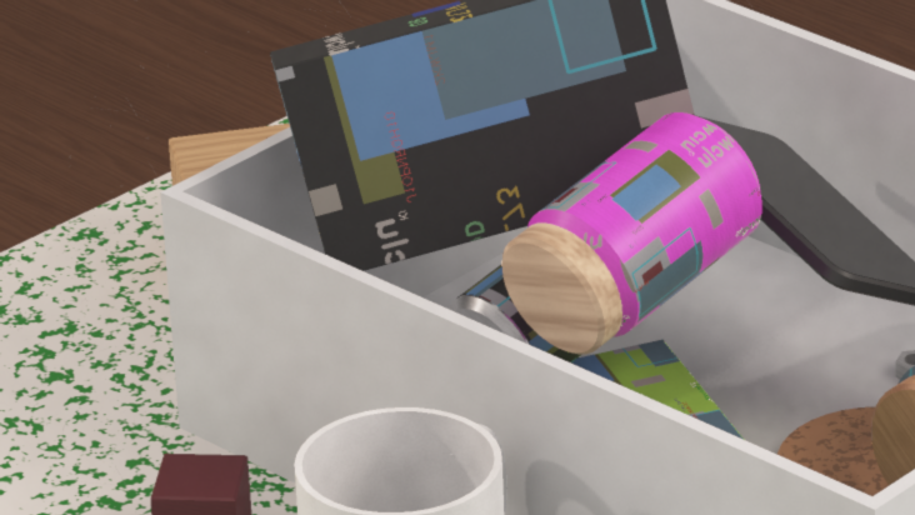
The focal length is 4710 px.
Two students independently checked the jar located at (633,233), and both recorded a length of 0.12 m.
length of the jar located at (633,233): 0.12 m
